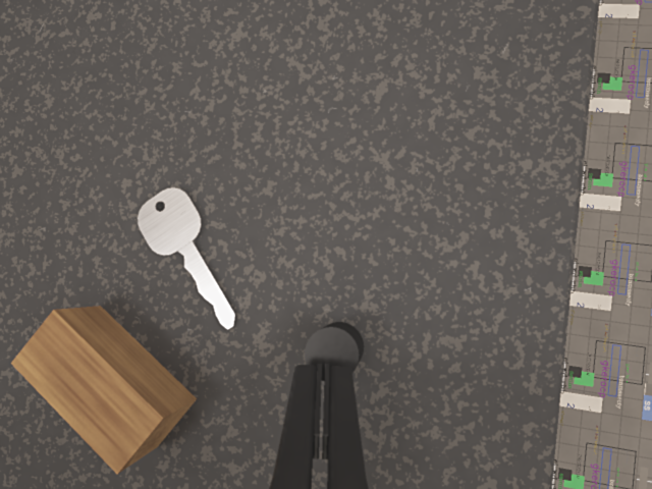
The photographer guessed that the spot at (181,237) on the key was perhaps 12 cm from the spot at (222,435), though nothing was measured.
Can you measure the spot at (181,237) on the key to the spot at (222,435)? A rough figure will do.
7 cm

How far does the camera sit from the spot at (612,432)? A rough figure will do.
88 cm

